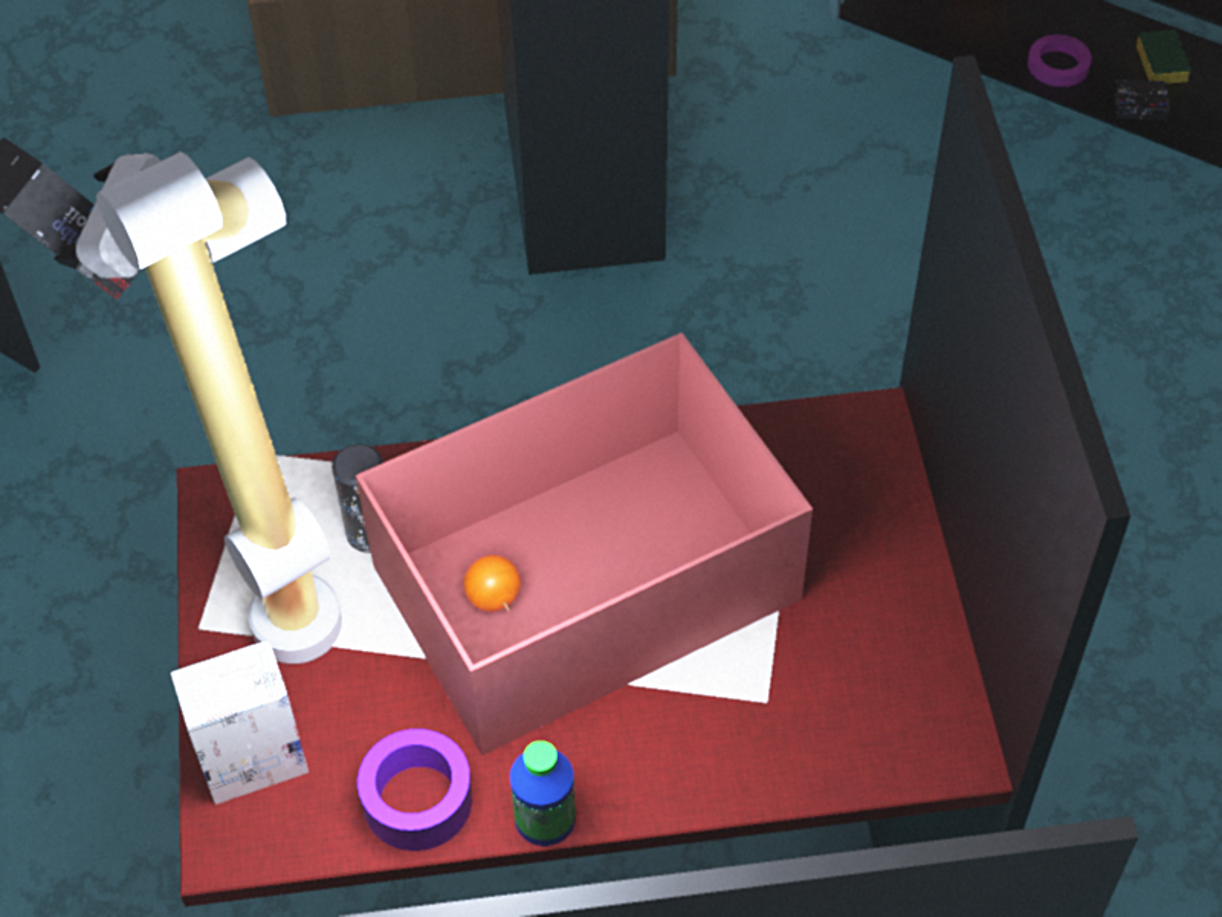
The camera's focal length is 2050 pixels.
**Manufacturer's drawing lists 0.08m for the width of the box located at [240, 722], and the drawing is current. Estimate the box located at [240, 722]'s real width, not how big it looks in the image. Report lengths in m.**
0.08m.

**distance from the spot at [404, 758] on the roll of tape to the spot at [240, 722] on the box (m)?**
~0.15m.

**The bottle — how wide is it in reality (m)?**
~0.05m.

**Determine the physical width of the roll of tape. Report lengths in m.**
~0.09m.

